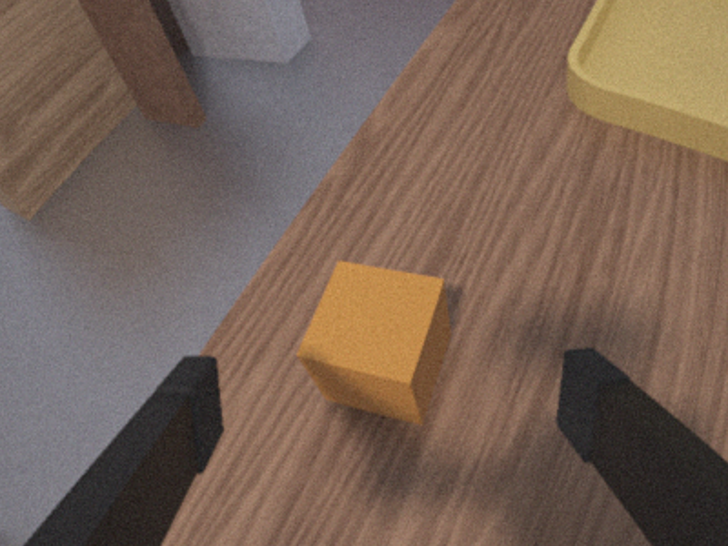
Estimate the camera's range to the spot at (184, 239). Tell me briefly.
It's about 1569 mm away.
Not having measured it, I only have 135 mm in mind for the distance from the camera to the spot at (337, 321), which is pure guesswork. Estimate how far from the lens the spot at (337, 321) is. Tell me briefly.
It's about 220 mm away.
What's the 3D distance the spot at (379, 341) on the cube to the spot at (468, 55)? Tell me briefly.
approx 275 mm
